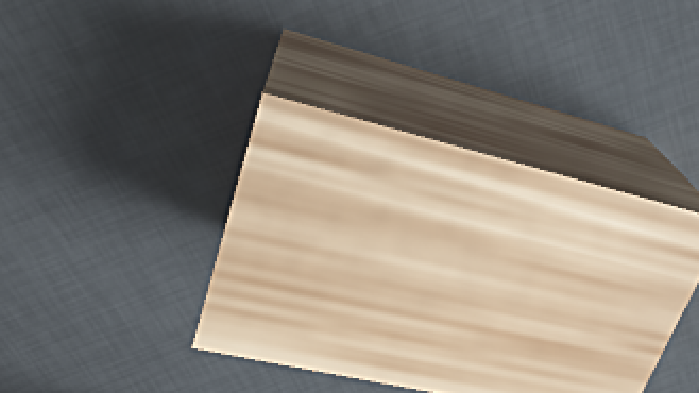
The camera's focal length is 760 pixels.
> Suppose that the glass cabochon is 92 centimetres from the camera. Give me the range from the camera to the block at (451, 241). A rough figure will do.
15 centimetres.
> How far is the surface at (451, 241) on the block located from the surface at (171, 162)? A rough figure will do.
8 centimetres.
